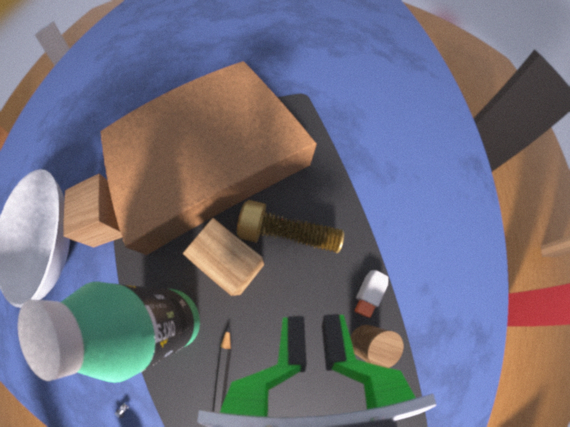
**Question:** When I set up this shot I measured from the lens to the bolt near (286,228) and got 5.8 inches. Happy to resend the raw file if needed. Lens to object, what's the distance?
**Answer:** 5.8 inches.

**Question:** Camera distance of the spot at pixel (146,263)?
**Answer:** 6 inches.

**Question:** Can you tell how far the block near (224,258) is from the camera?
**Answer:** 4.8 inches.

